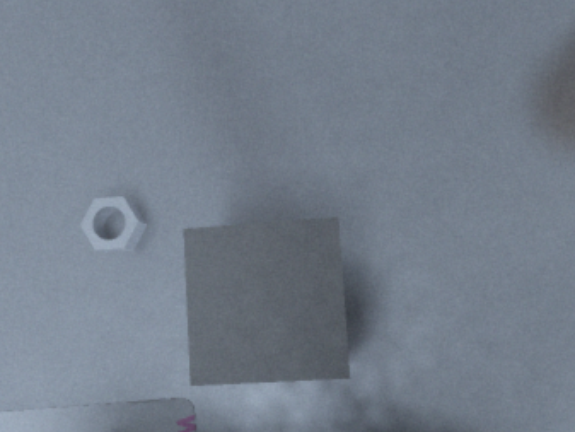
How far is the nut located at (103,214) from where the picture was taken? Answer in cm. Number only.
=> 14.3
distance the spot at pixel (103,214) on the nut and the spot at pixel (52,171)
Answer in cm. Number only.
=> 2
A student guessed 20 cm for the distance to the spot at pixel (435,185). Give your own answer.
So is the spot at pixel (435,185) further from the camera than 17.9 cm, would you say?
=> nope
